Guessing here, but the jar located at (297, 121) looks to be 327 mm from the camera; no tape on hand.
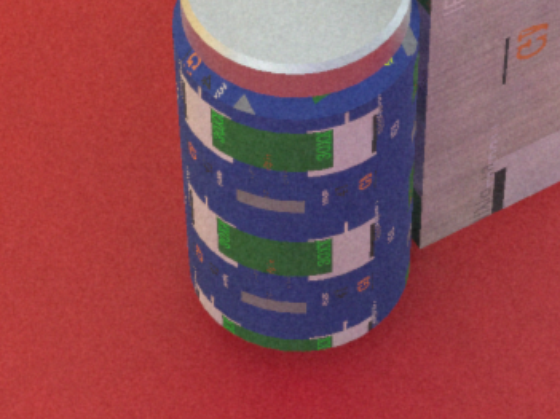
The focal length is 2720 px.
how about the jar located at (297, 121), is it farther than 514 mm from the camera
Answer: Yes.
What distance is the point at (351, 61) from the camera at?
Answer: 798 mm.
